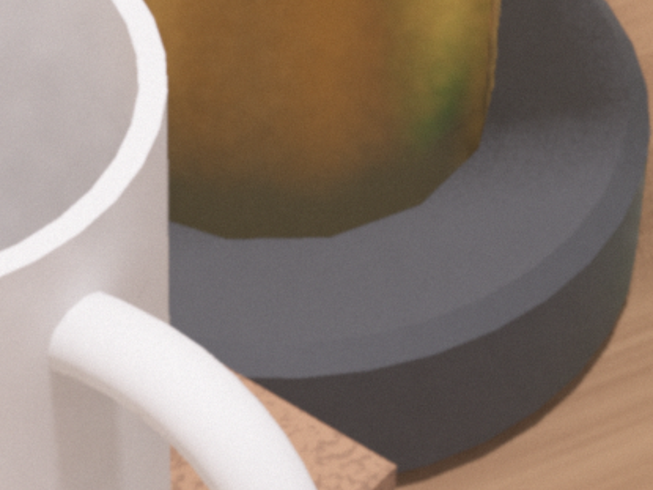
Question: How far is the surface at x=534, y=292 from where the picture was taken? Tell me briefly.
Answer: That's 24.9 inches.

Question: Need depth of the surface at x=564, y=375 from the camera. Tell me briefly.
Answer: 25.8 inches.

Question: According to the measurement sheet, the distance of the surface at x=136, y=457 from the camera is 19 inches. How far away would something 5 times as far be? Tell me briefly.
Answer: Going by the figure you gave, it's 95 inches.

